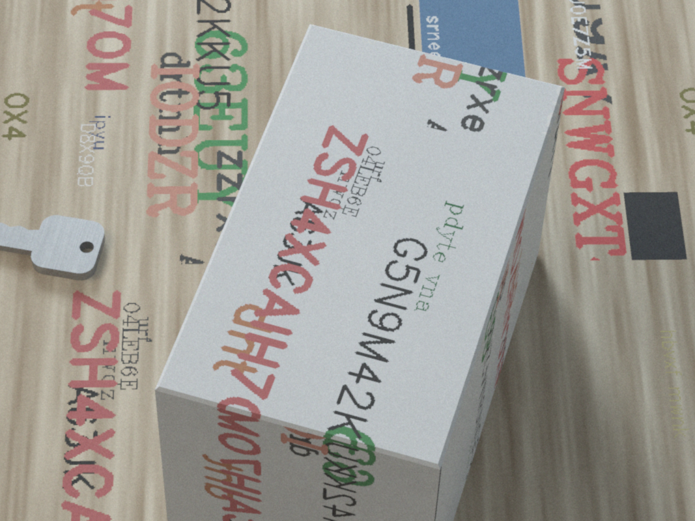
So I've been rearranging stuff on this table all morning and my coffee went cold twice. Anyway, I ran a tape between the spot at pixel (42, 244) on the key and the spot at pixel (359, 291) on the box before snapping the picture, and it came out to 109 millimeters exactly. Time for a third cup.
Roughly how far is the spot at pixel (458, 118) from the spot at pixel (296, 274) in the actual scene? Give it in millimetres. I get 54 millimeters.
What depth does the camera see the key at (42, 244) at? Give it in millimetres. The camera is 520 millimeters from the key at (42, 244).
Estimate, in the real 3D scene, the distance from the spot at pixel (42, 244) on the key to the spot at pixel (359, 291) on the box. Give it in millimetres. 109 millimeters
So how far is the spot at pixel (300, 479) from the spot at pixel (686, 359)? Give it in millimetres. Straight line: 114 millimeters.
